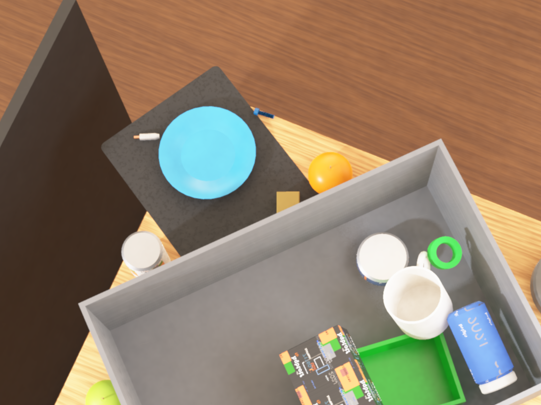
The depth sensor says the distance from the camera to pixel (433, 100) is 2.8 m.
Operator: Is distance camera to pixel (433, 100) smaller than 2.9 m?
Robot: yes
